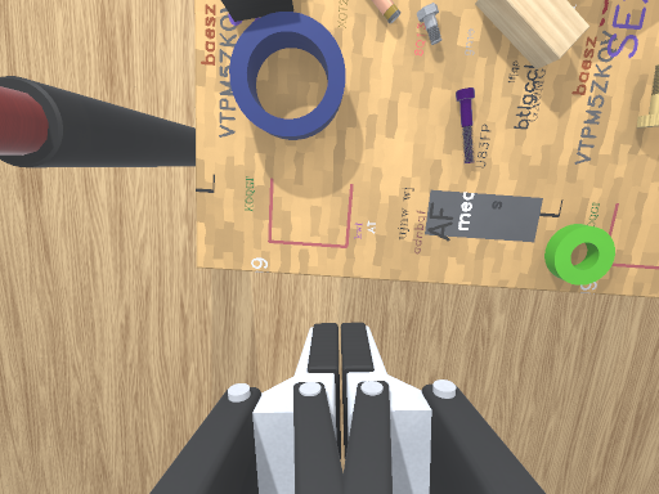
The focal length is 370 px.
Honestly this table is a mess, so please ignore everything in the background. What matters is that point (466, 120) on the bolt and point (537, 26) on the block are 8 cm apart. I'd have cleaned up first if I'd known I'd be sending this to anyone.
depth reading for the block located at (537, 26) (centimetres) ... 27.8
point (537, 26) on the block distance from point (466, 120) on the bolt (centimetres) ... 8
